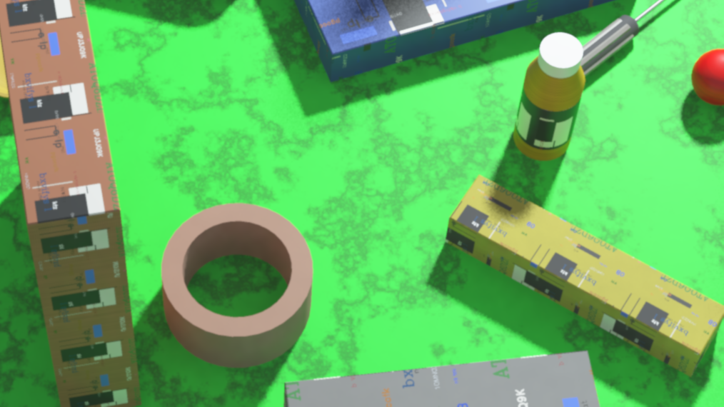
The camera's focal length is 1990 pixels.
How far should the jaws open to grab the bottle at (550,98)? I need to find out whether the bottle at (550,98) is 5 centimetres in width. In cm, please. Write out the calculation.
Distance ≈ 142.6 cm
Edges: (522, 90), (579, 102)
Apparent size = √((579 - 522)² + (102 - 90)²) = 58 px
Actual size = distance × apparent size / focal length = 142.6 × 58 / 1990 = 4.2 cm
